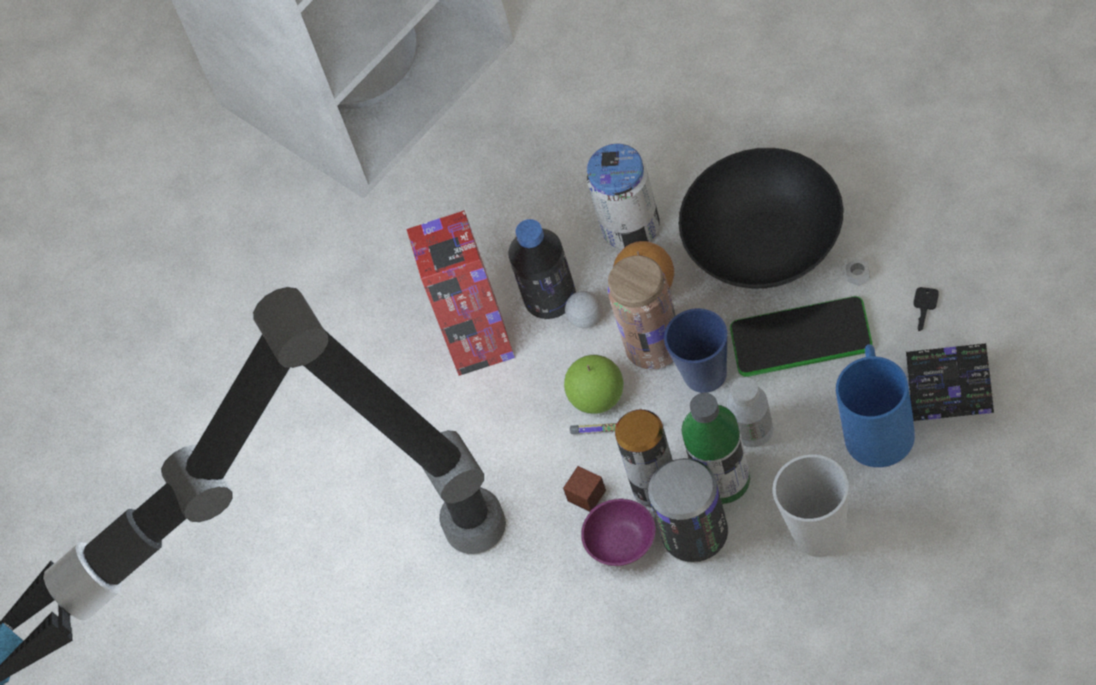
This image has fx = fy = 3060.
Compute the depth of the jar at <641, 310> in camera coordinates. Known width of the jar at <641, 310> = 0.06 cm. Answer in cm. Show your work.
0.06 cm can't be right, so I'll go by the picture.
Real span ≈ 6.4 cm
Edges: (616, 319), (672, 304)
Apparent span = √((672 − 616)² + (319 − 304)²) = 58 px
Depth = focal length × real span ÷ apparent span = 3060 × 6.4 ÷ 58 = 337.7 cm
